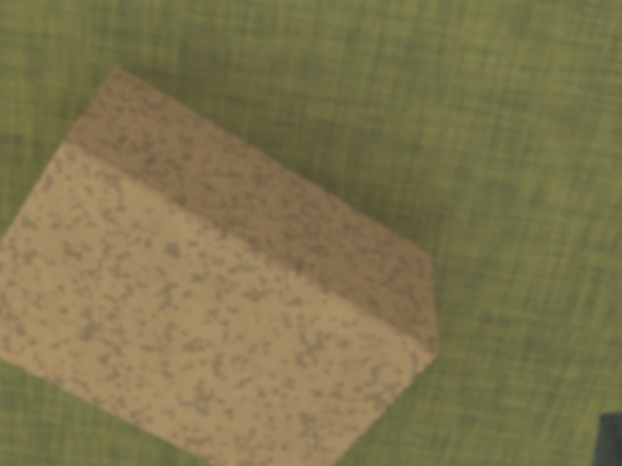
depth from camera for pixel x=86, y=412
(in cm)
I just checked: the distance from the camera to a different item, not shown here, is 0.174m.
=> 24.7 cm
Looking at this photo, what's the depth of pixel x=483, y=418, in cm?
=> 24 cm
